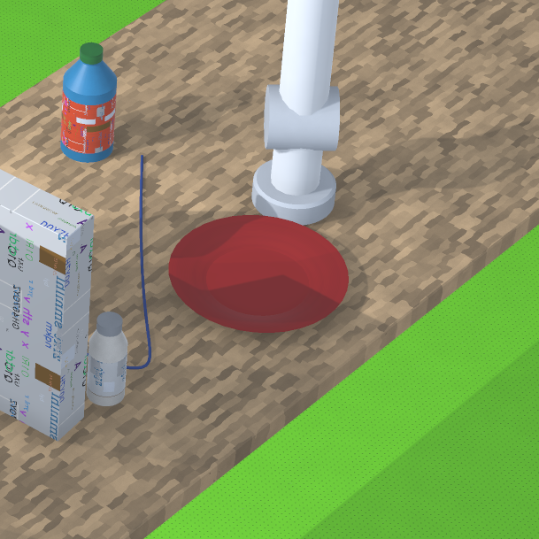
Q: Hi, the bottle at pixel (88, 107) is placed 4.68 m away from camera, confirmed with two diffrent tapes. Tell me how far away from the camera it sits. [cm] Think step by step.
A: Depth = 468.0 cm (from the question)
So the depth is 468.0 cm.
